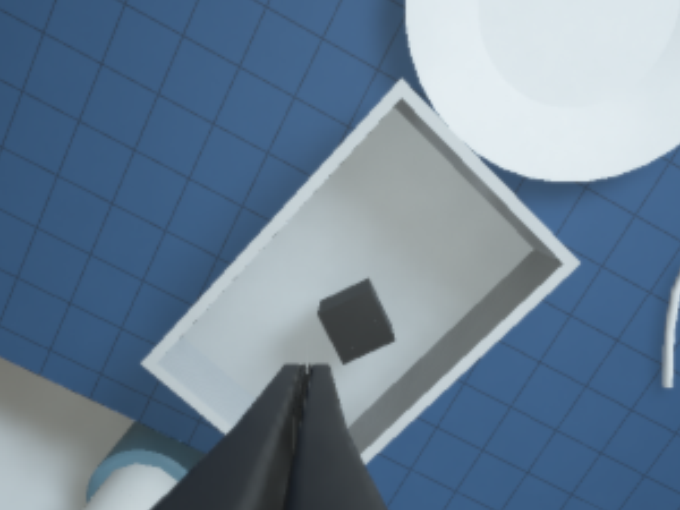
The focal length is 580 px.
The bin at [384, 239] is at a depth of 41.9 cm.
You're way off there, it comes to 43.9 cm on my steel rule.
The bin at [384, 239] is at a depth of 43.9 cm.
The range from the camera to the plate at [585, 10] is 41.1 cm.
